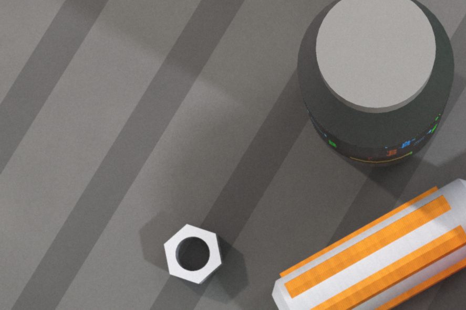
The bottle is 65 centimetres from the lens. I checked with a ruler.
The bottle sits 65 centimetres from the camera.
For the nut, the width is 3 centimetres.
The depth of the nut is 79 centimetres.
